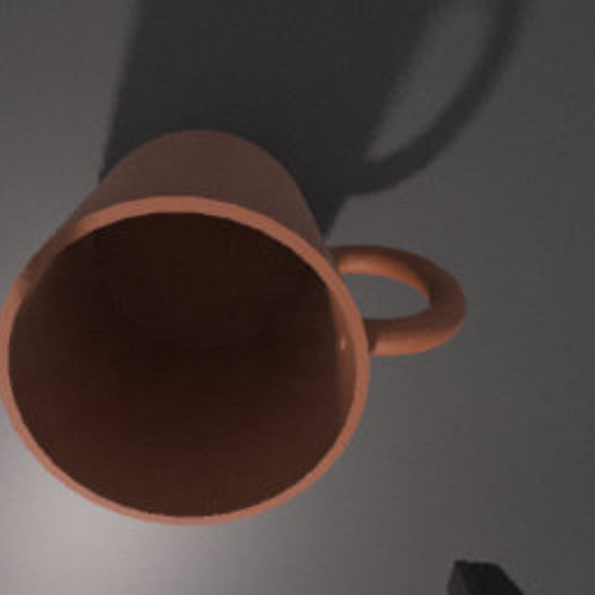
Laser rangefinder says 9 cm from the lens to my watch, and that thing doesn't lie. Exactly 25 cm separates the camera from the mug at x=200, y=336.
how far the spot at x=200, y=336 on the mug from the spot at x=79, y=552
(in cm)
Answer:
It comes to 14.6 cm.
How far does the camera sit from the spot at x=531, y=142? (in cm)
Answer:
24.2 cm.
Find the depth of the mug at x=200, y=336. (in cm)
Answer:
The depth is 25 cm.
